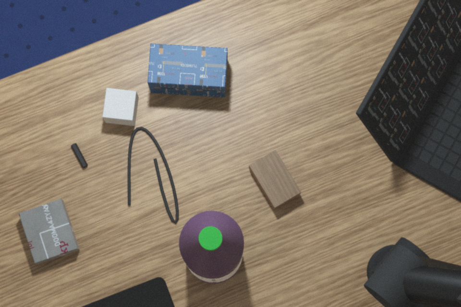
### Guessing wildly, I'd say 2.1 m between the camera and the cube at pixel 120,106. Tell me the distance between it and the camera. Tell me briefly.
It's 1.69 m away.

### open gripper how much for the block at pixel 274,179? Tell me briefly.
0.05 m

